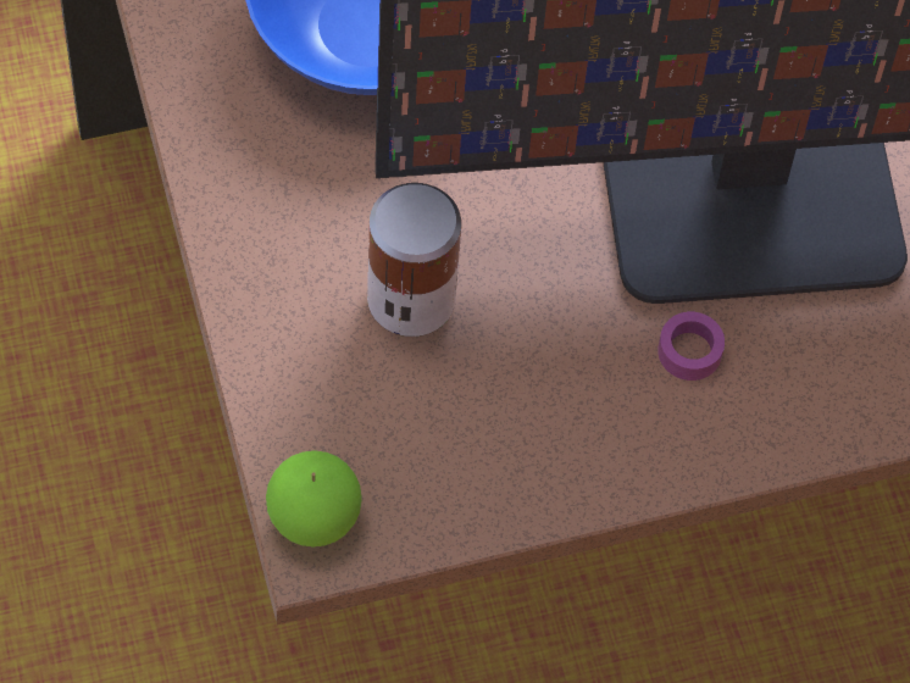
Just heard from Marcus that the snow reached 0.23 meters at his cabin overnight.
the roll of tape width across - 0.05 meters.
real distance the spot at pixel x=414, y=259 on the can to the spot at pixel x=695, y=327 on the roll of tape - 0.24 meters.
